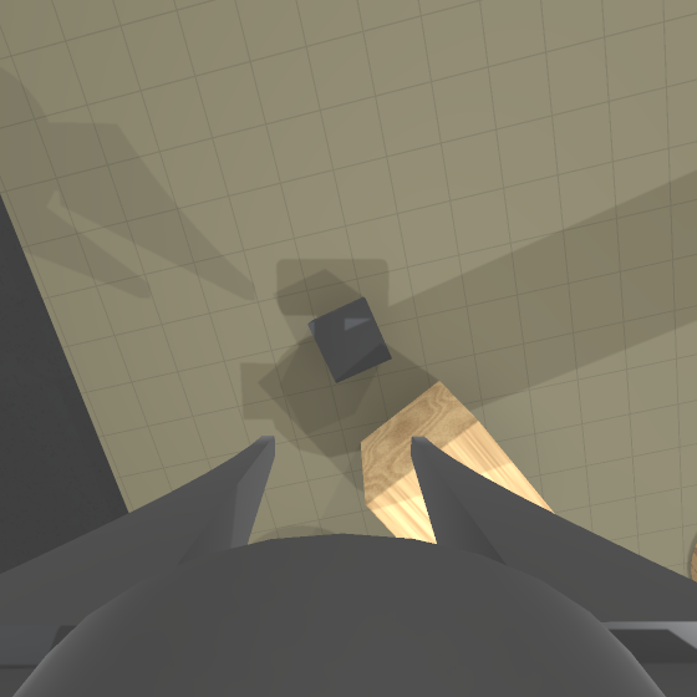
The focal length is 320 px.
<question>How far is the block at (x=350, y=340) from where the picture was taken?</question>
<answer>Approximately 0.157 metres</answer>
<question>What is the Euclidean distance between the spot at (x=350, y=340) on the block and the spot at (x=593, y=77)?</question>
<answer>Approximately 0.172 metres</answer>
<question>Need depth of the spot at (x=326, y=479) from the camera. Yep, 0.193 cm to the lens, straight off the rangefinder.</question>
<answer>It looks closer to 0.193 metres, so I'd double-check that 0.193 cm.</answer>
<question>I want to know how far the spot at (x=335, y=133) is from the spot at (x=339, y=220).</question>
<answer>Approximately 0.041 metres</answer>
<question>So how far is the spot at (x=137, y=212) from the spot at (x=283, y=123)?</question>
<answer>Approximately 0.087 metres</answer>
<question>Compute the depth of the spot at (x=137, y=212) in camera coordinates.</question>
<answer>Approximately 0.165 metres</answer>
